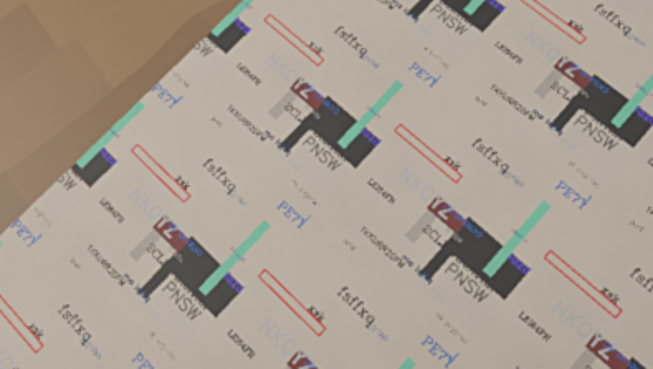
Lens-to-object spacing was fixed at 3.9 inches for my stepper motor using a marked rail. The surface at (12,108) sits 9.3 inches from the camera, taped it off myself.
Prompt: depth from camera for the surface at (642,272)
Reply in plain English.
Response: The depth is 7.4 inches.

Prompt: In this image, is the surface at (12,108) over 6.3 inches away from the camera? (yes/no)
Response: yes

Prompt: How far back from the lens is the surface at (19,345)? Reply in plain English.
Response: The depth is 8.6 inches.

